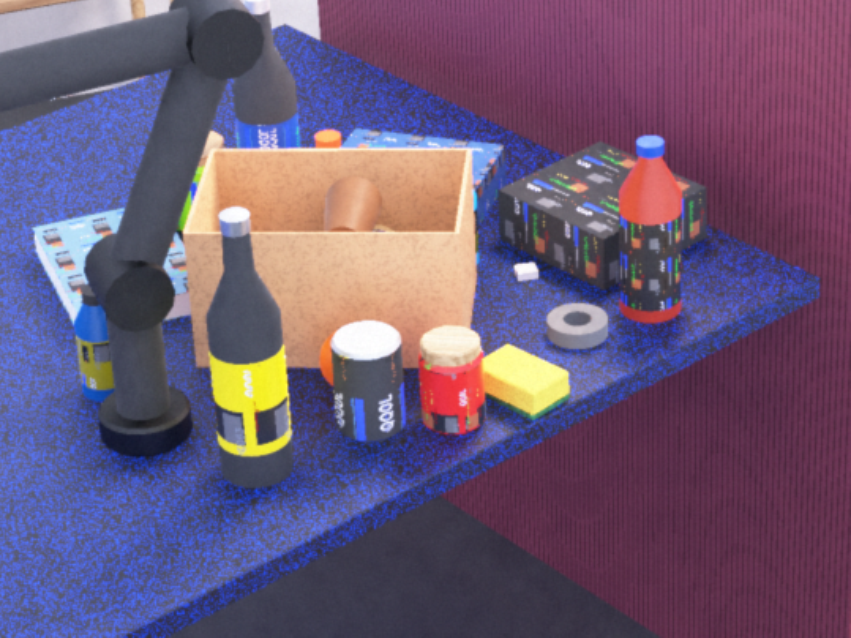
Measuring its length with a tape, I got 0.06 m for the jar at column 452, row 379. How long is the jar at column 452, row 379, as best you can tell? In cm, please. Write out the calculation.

Real size = 6.0 cm (given)
There's nothing to calculate: the length is 6.0 cm.
